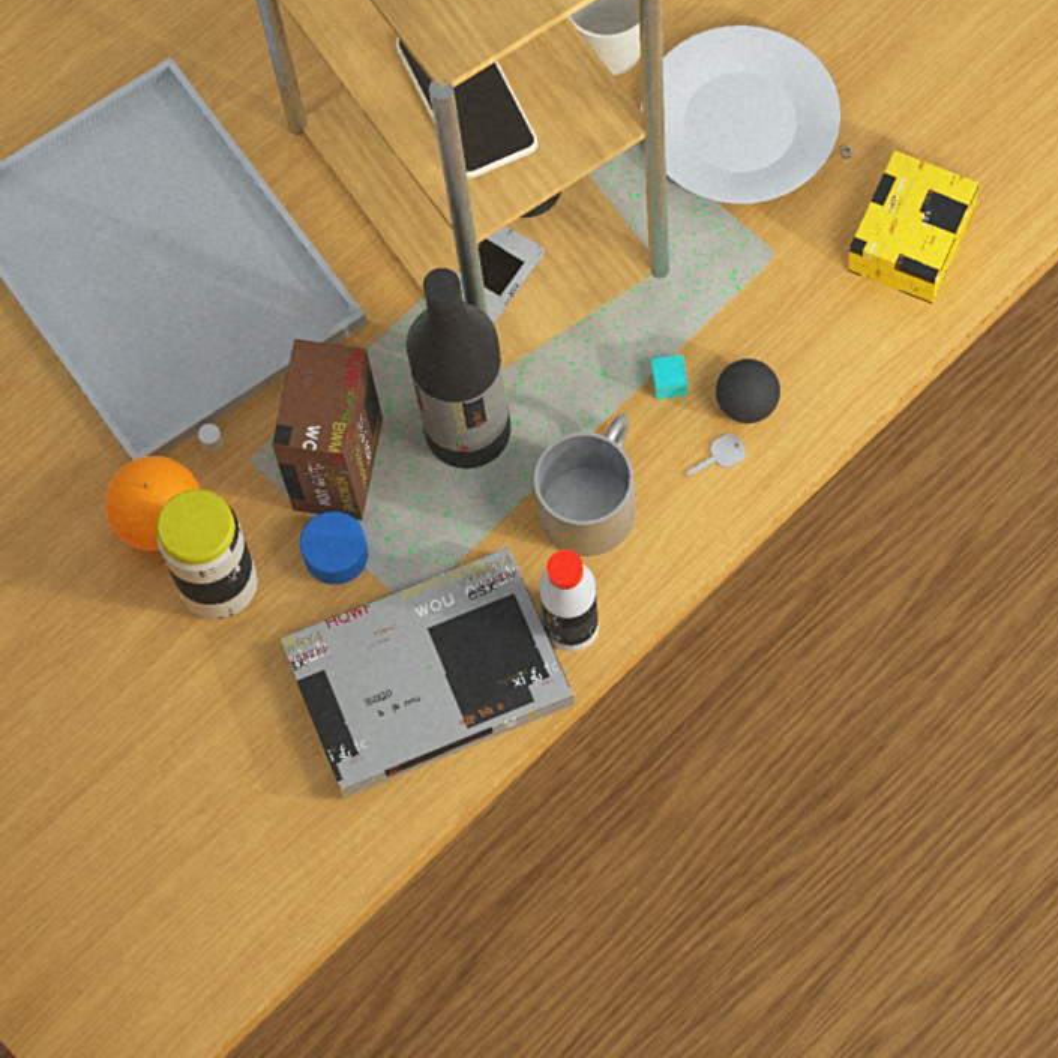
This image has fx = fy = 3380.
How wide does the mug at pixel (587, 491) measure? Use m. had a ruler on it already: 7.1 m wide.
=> Roughly 0.08 m. The 7.1 m figure must have the wrong number or unit.
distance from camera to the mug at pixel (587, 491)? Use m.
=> Around 2.93 m.
